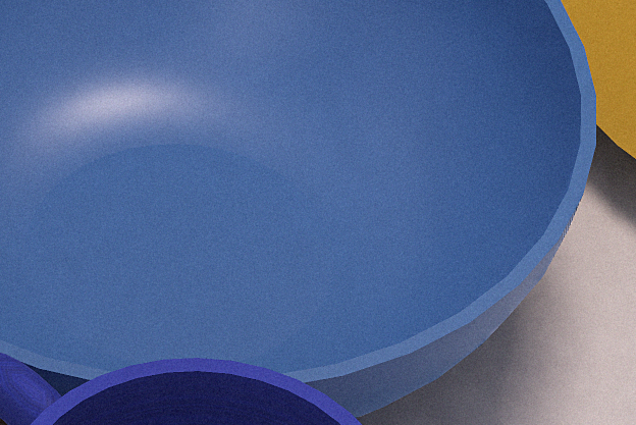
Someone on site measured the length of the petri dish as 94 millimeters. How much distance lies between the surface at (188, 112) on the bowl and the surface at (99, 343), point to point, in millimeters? 68
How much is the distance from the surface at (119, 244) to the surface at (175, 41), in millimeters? 54
